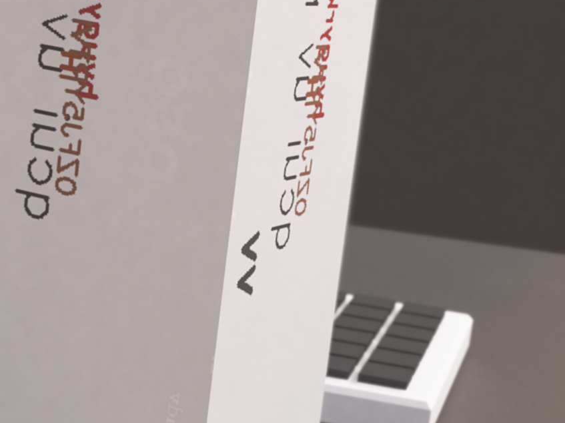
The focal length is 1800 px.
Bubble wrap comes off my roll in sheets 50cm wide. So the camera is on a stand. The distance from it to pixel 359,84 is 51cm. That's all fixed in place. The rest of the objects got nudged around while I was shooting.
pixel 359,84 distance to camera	51cm.
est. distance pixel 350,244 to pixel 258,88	58.7cm.
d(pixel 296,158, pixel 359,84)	3.8cm.
